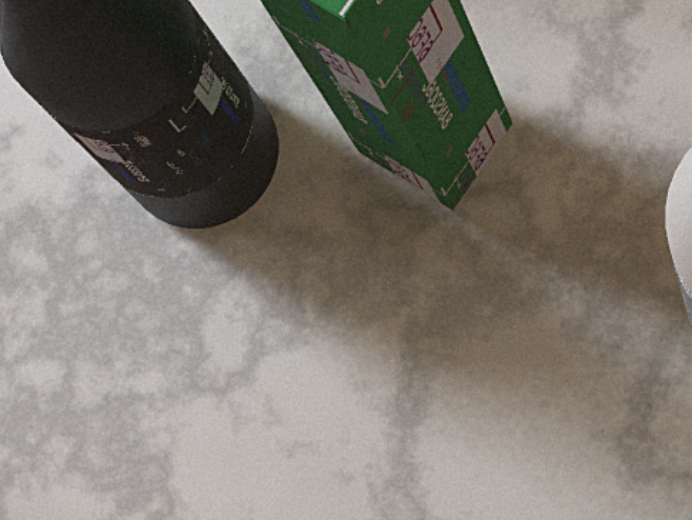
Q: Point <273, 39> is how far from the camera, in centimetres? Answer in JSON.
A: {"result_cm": 89.4}
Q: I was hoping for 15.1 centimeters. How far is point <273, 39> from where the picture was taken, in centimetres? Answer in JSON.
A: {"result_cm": 89.4}
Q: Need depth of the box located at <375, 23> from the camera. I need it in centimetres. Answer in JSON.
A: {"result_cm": 69.9}
